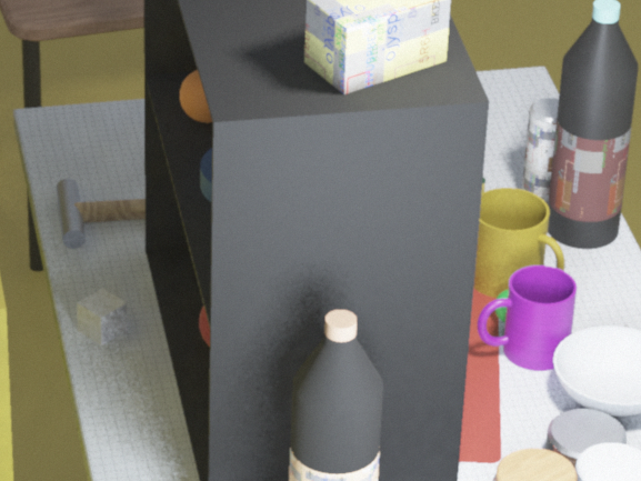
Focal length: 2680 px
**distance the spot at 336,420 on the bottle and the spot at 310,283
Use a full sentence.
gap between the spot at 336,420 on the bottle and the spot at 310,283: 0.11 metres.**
The direct distance between the spot at 336,420 on the bottle and the spot at 310,283 works out to 0.11 metres.

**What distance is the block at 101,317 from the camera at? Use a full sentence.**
The depth of the block at 101,317 is 2.29 metres.

